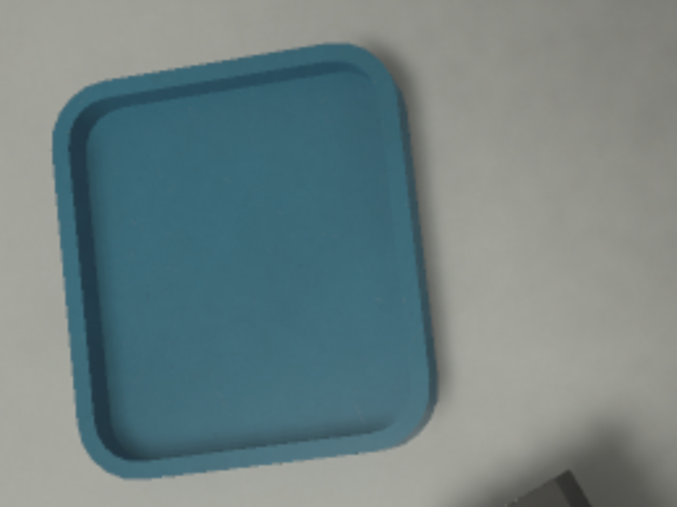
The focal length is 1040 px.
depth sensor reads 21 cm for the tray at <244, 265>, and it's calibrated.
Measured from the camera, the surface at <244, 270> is 21 cm away.
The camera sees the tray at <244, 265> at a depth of 21 cm.
